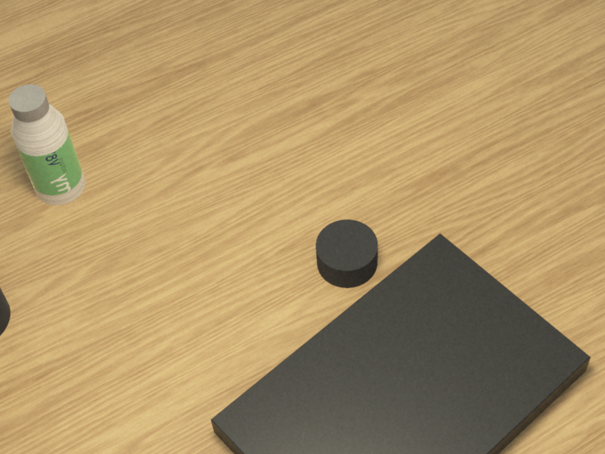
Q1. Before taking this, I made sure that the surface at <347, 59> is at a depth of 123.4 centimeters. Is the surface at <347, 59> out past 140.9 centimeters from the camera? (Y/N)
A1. N.

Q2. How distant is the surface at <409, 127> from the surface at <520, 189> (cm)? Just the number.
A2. 14.1

